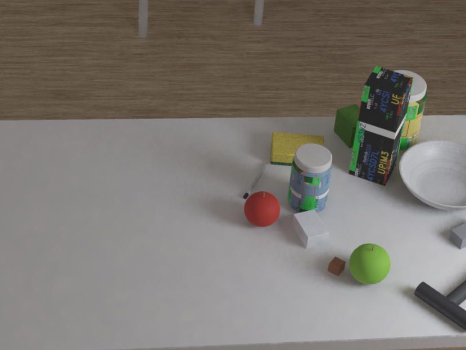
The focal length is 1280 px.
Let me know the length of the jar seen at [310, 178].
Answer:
The longest visible dimension of the jar seen at [310, 178] is 0.4ft.
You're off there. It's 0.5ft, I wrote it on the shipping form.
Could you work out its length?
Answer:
The true length of the jar seen at [310, 178], not its pixel size, is 0.5ft.
